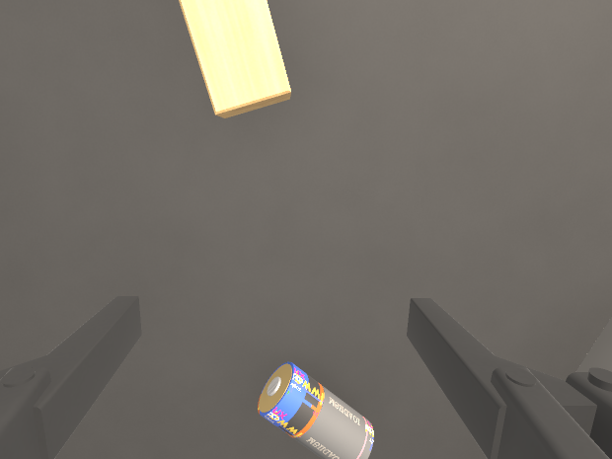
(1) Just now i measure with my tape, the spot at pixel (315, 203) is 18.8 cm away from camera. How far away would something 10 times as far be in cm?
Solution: 188
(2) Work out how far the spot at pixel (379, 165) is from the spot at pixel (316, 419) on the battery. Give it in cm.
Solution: 13.4
